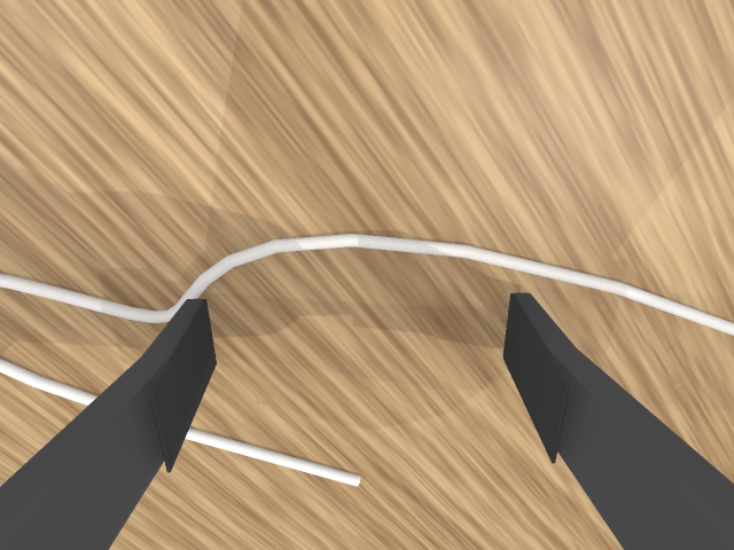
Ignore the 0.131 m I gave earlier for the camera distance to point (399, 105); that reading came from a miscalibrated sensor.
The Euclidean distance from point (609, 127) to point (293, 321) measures 0.096 m.
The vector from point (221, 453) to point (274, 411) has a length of 0.025 m.
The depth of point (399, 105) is 0.121 m.
